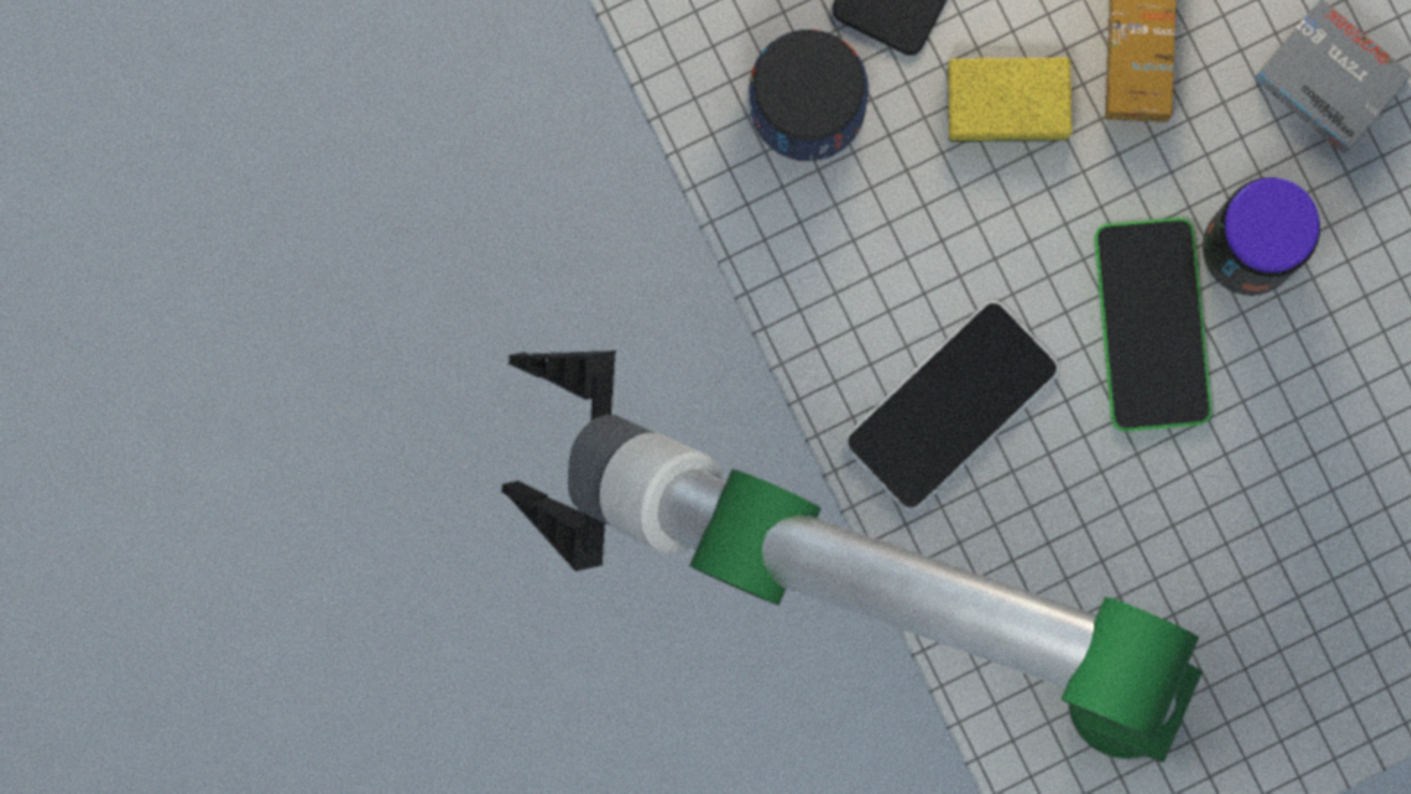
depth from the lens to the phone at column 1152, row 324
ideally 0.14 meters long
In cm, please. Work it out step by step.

True size ≈ 15.0 cm
Opposite edges: (1143, 221), (1162, 429)
Size in pixels = √((1162 - 1143)² + (429 - 221)²) = 209 px
Focal length ≈ 4270 px
Distance from the camera = focal length × true size / size in pixels = 4270 × 15.0 / 209 = 306.5 cm
